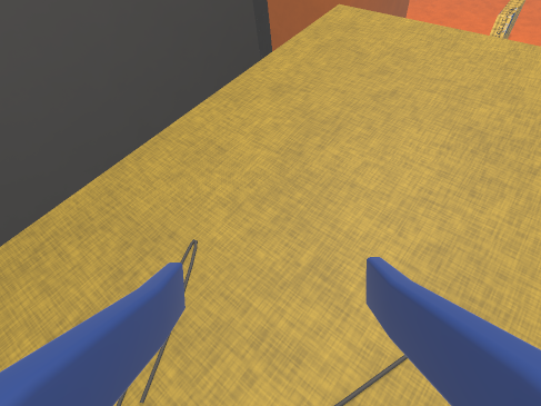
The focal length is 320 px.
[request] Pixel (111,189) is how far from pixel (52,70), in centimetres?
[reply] About 29.2 centimeters.
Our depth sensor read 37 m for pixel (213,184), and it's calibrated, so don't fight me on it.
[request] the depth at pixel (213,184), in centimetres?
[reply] That 37 m doesn't fit this picture. I'd estimate 37.3 centimeters.
